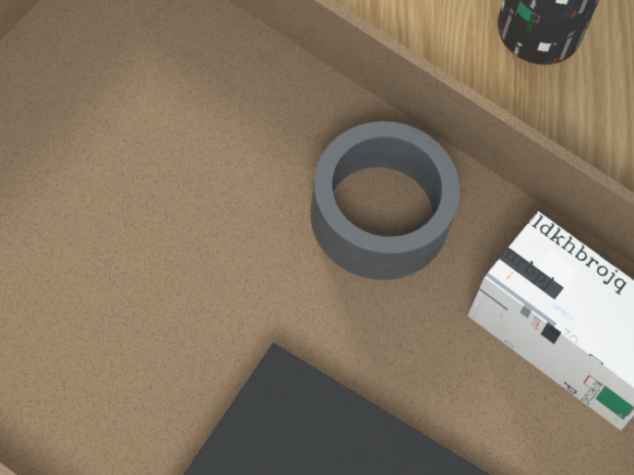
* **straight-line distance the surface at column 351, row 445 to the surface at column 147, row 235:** 21.6 cm
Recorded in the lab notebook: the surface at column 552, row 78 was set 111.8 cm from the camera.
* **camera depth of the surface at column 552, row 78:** 111.8 cm
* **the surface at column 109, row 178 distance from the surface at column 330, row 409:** 23.5 cm
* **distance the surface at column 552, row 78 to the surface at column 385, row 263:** 21.1 cm
